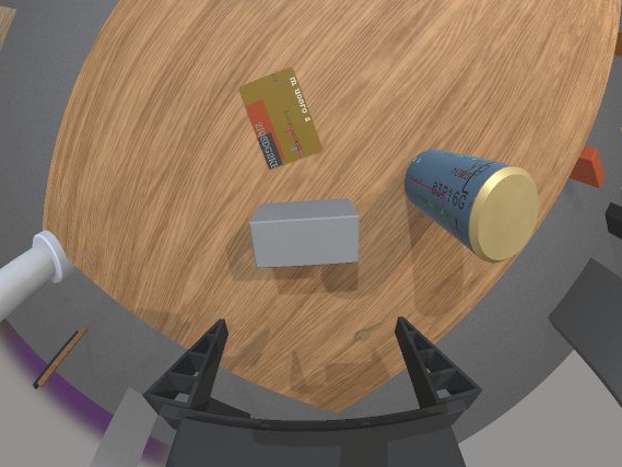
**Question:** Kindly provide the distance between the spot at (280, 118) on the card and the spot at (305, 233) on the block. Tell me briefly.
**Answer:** Roughly 0.109m.

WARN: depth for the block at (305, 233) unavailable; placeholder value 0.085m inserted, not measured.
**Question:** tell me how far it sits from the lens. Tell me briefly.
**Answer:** Maybe 0.199m.

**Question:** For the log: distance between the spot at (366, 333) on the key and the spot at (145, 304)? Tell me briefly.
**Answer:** Somewhere around 0.306m.

